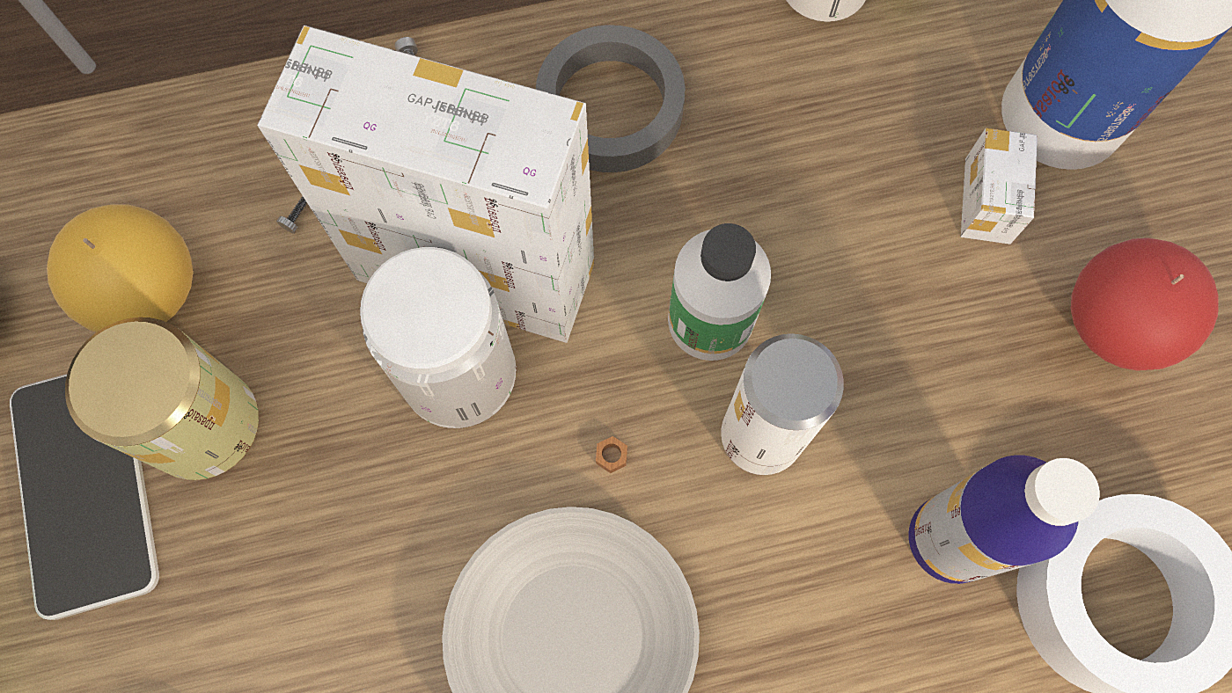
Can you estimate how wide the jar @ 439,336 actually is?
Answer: 73 millimetres
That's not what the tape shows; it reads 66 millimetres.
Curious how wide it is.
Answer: 66 millimetres
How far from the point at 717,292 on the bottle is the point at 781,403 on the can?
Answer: 78 millimetres
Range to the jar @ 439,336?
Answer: 511 millimetres
